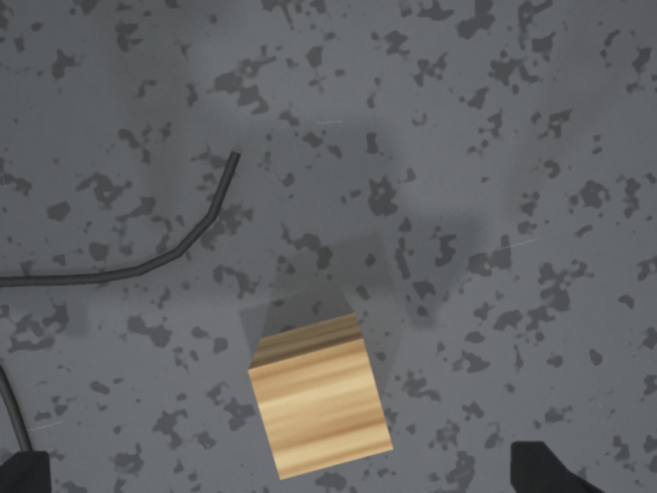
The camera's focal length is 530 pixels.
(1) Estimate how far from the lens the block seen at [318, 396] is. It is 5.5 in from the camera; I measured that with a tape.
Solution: 5.5 in.
